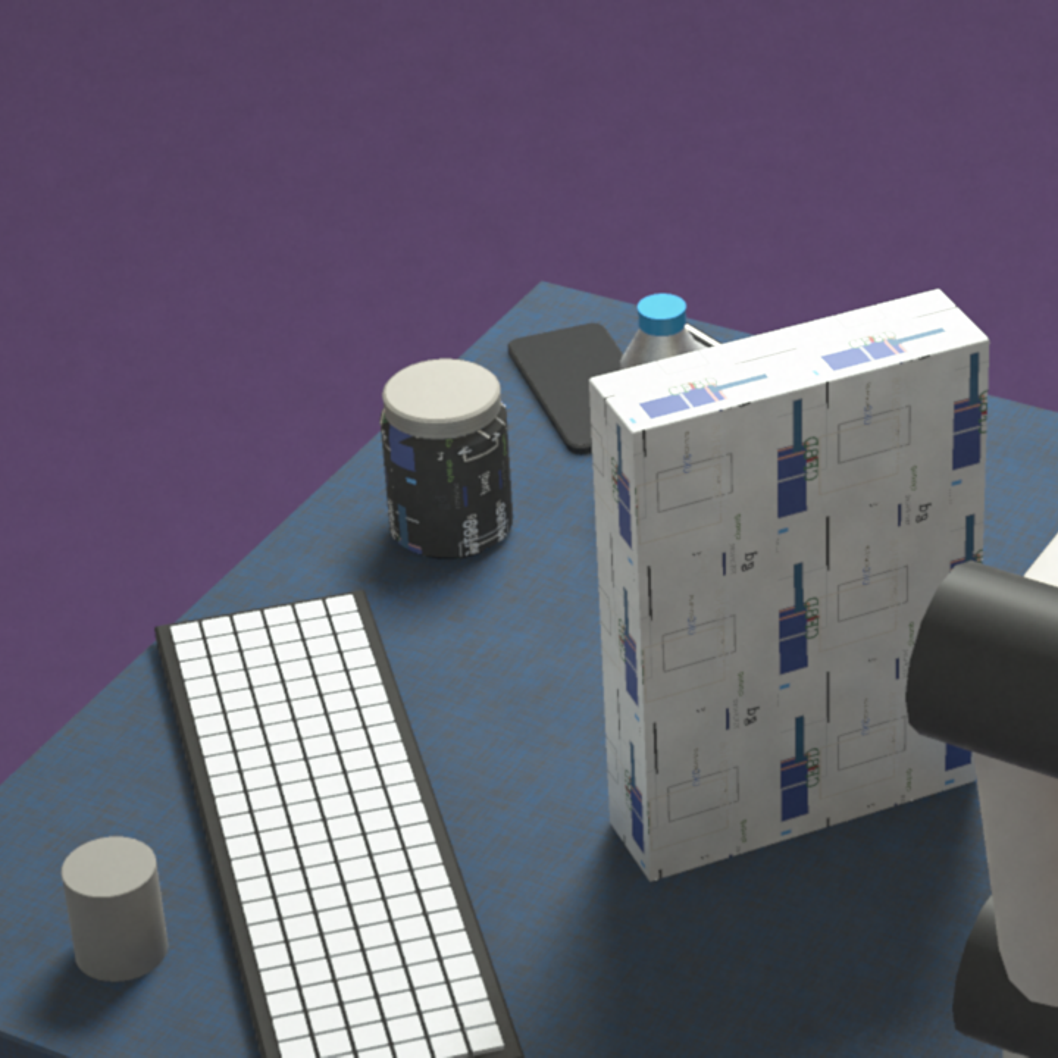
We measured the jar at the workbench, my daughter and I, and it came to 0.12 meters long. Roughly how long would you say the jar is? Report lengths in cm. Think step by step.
Physical span: about 12.0 cm (from the question)
There's nothing to calculate: the length is 12.0 cm.
